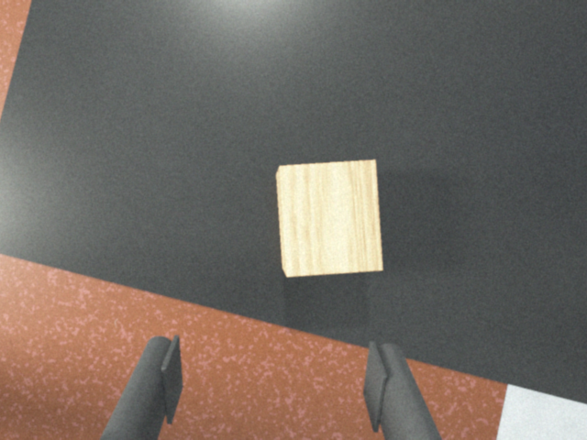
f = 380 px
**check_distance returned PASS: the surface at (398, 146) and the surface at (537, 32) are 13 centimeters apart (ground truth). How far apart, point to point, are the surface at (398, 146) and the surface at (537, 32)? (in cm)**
13 centimeters

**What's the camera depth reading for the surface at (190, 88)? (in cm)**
26.5 centimeters

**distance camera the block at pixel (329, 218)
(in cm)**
23.1 centimeters

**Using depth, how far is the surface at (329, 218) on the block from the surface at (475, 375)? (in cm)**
16.6 centimeters

